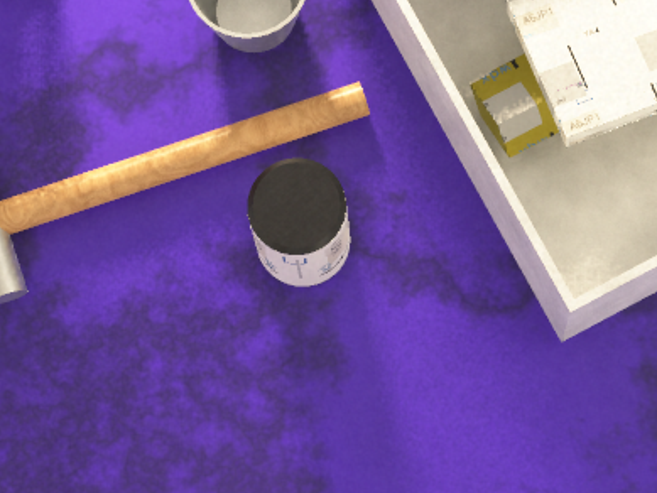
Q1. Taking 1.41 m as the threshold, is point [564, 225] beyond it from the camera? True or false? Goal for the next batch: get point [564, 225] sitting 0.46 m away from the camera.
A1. True.

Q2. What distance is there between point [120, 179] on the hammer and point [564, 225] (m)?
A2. 0.31 m.

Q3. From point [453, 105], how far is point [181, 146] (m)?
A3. 0.21 m.

